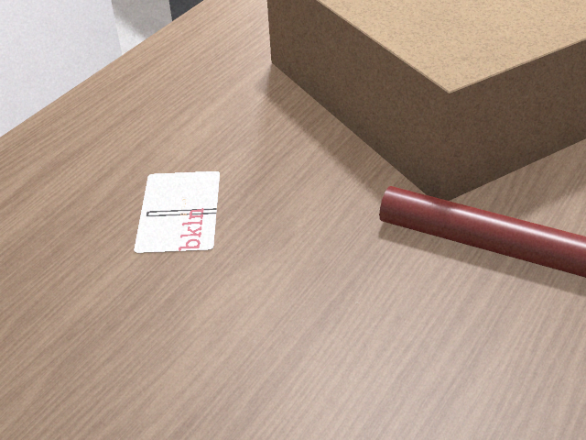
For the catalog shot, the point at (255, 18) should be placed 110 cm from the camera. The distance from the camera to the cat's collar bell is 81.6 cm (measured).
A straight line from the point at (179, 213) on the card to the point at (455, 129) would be 20.1 cm long.
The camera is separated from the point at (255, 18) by 80.2 cm.
